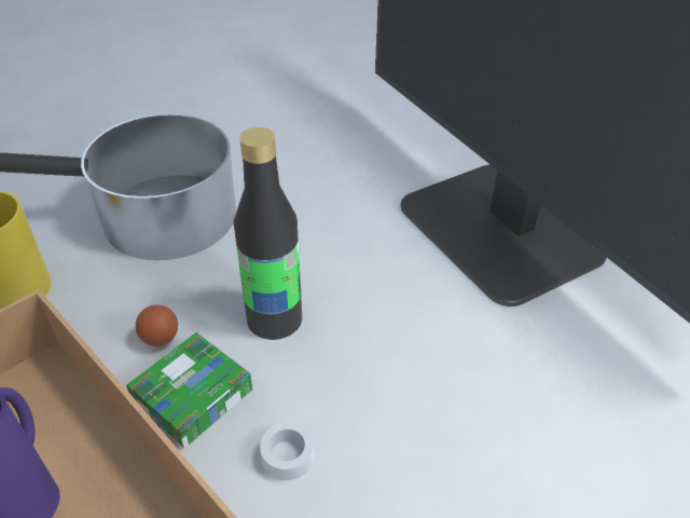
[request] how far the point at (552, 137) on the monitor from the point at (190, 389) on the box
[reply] 437 mm
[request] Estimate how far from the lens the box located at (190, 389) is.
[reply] 636 mm
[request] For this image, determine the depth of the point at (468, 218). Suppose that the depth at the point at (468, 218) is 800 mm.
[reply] 800 mm
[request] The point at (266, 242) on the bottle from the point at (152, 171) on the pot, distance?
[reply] 331 mm
